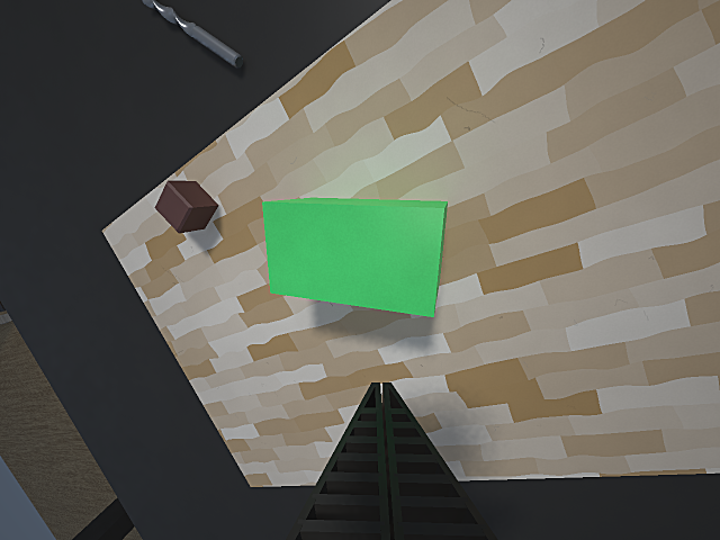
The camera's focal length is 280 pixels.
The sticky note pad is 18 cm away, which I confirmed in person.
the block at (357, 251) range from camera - 10.9 cm
